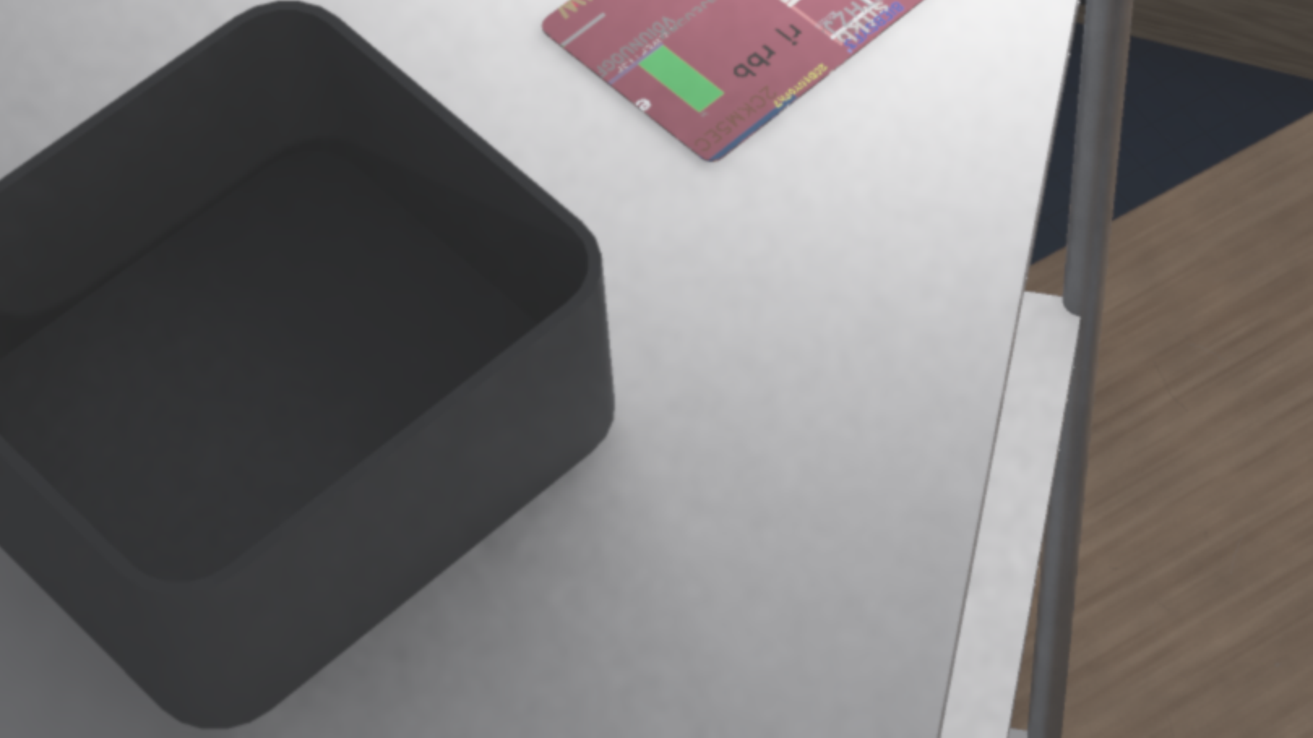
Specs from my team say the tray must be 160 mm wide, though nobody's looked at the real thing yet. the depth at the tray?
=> Approx. 714 mm.
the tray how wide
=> Approx. 119 mm.
